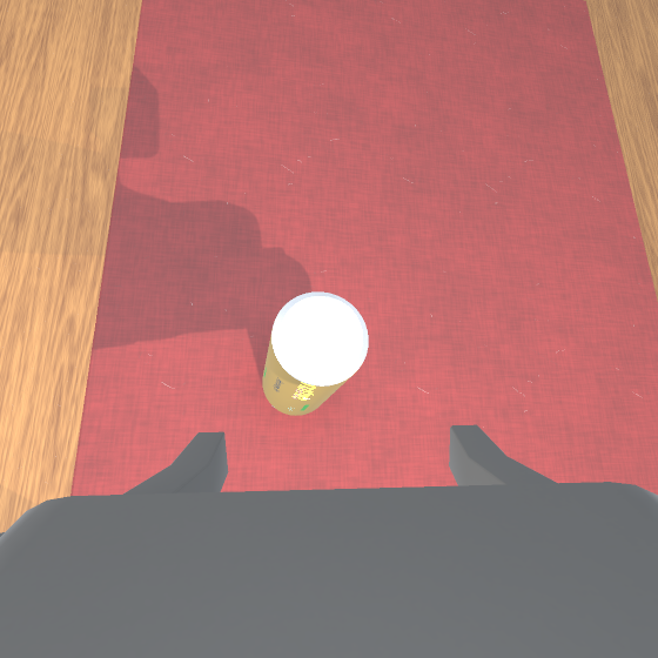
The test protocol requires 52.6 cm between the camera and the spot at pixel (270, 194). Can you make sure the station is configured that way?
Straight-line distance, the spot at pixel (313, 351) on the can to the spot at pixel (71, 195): 129.9 cm.
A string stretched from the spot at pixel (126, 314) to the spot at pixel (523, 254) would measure 36.2 cm.
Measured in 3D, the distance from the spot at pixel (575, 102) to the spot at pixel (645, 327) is 26.5 cm.
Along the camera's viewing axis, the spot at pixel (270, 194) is 42.3 cm out.
